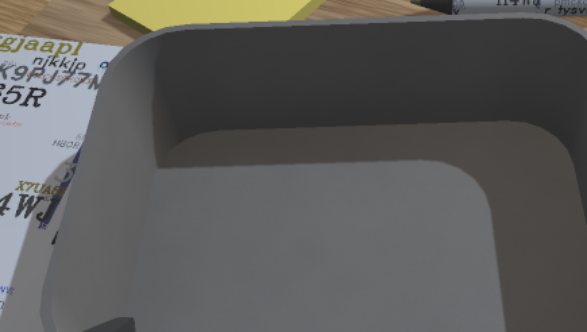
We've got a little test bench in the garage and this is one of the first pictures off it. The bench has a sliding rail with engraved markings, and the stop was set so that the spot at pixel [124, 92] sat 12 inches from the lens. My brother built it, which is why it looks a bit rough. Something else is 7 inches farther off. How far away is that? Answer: Going by the figure you gave, it's 19 inches.
